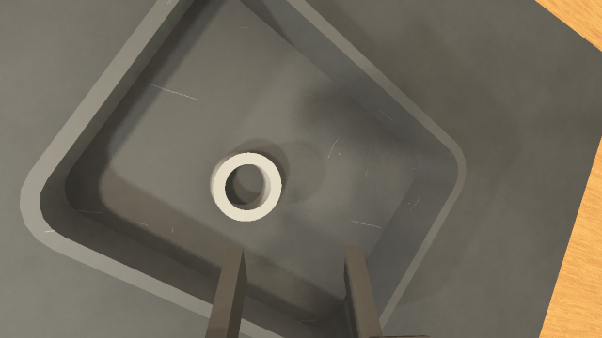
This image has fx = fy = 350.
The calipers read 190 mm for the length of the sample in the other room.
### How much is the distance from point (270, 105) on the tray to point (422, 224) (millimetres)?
150 mm

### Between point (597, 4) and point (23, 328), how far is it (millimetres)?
2310 mm

